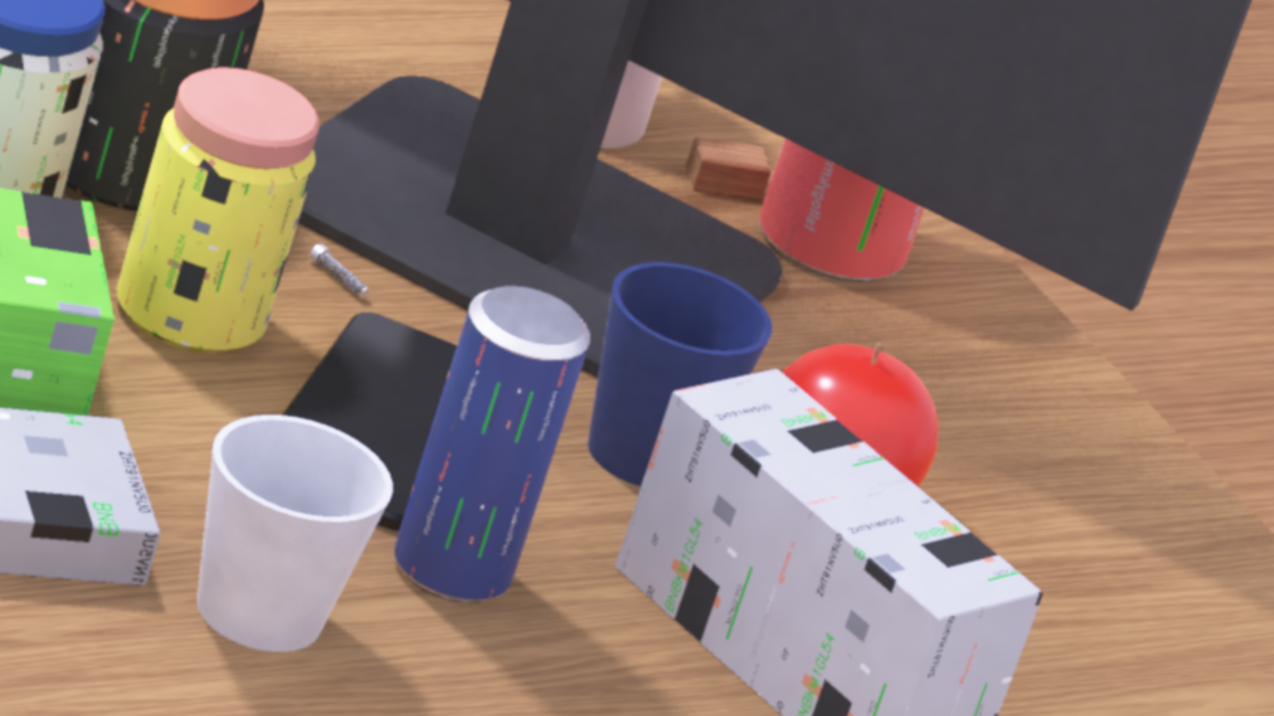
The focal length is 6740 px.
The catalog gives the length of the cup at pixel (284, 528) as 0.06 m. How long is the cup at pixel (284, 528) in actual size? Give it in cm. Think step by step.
True size ~ 6.0 cm (your figure)
Answer: 6.0 cm
